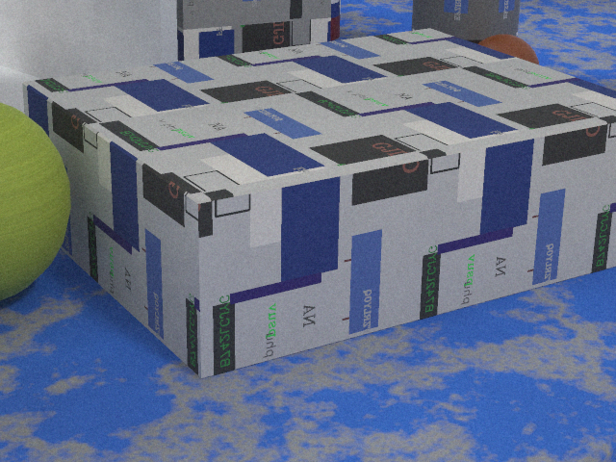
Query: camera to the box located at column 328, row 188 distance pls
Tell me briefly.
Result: The distance from the camera to the box located at column 328, row 188 is 39.8 cm.
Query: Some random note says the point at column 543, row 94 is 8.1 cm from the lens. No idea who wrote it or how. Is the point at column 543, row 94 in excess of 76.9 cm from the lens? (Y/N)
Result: N
